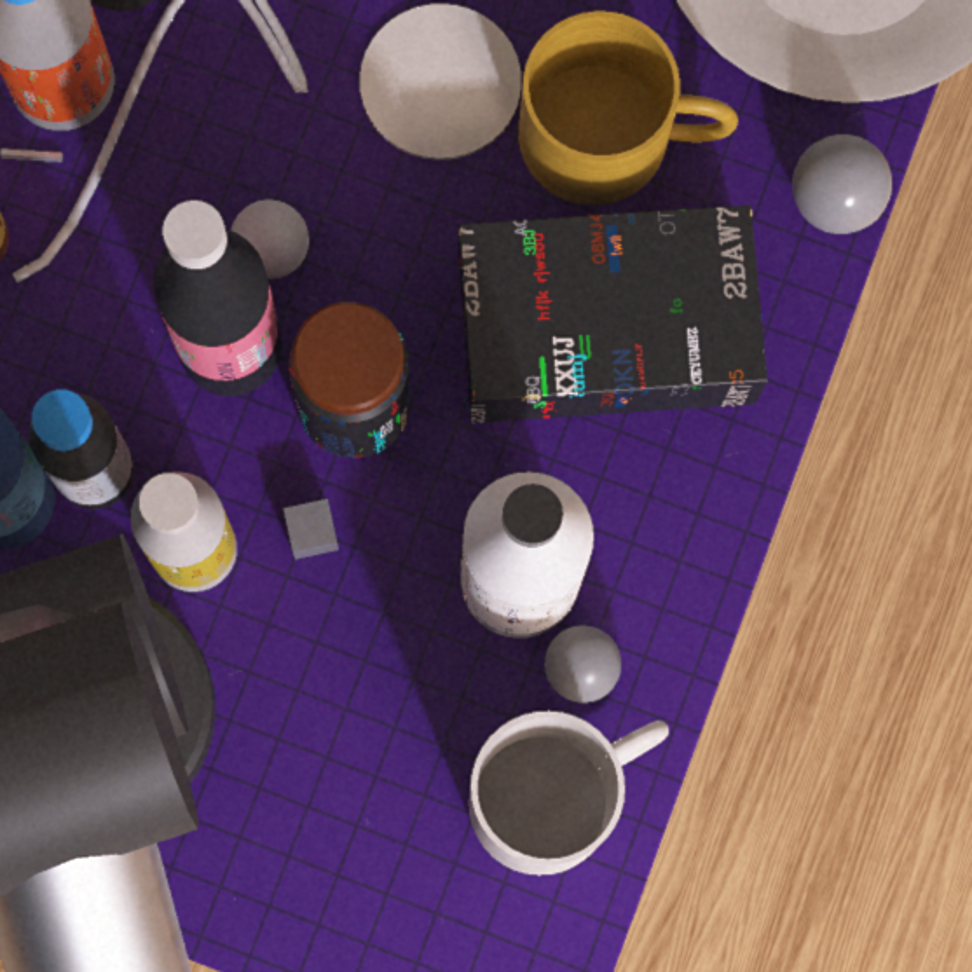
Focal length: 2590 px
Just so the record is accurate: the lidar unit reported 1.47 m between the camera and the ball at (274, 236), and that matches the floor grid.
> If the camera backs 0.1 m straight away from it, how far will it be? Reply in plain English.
It works out to 1.57 m.
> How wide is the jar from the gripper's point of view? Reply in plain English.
The jar has a width of 0.06 m.
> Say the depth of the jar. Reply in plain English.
Measured from the camera, the jar is 1.38 m away.
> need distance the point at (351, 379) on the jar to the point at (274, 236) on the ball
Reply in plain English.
As the crow flies, the point at (351, 379) on the jar to the point at (274, 236) on the ball is 0.13 m.
